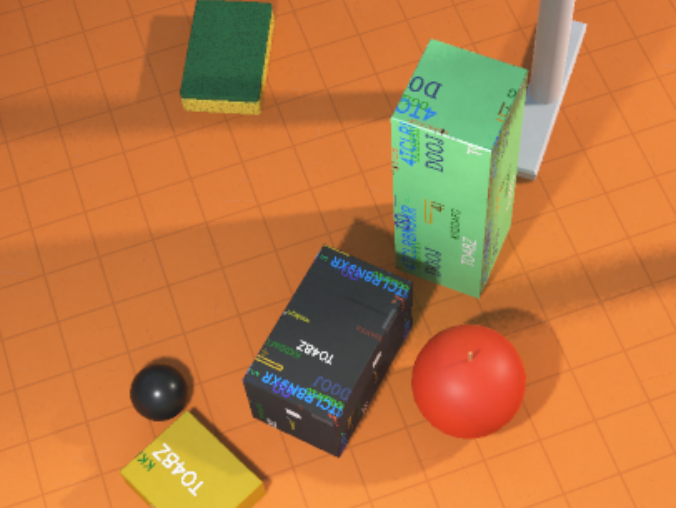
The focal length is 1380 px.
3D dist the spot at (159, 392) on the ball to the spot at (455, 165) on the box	10.8 inches
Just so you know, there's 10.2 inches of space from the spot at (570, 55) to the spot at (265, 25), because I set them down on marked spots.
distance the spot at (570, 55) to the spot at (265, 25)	10.2 inches
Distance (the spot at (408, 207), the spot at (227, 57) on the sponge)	10.2 inches
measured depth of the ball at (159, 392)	39.6 inches
